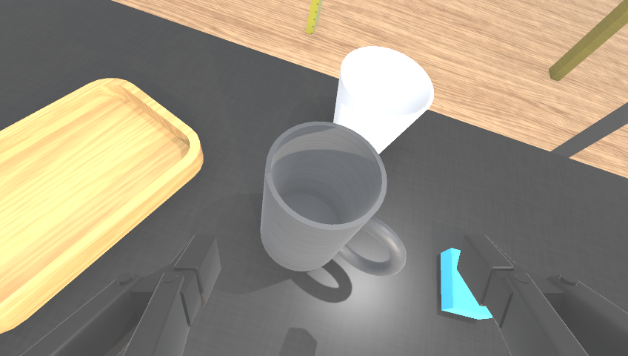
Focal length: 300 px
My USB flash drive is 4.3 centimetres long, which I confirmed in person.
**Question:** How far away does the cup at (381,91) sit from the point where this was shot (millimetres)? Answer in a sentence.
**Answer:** The cup at (381,91) sits 297 mm from the camera.

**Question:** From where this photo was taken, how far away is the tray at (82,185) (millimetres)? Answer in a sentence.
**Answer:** The tray at (82,185) has a depth from the camera of 237 mm.

